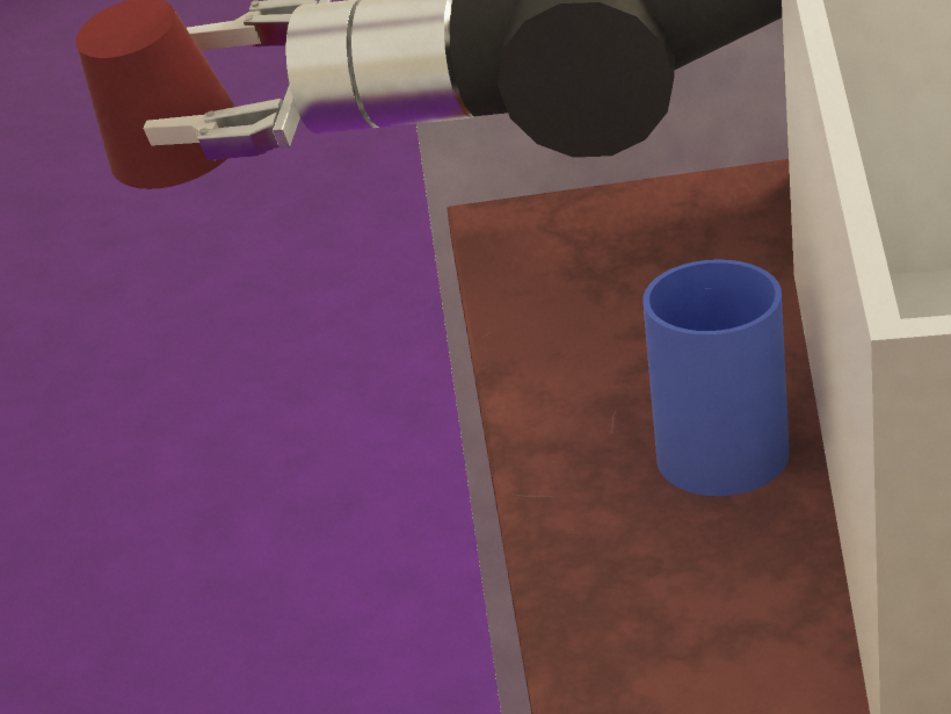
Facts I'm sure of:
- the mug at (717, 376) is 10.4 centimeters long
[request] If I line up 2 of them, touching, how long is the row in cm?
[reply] 20.8
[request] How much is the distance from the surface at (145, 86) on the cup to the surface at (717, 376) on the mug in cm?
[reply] 36.4
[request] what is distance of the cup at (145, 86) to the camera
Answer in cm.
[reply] 111.6
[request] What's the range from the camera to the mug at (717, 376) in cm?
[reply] 94.9
